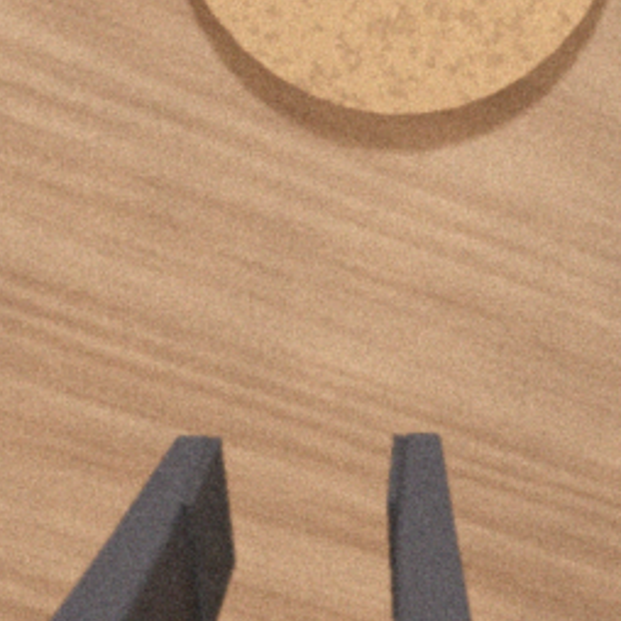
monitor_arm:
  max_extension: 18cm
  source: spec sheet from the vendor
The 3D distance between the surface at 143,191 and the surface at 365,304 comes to 5.4cm.
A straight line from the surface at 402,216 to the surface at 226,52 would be 5cm long.
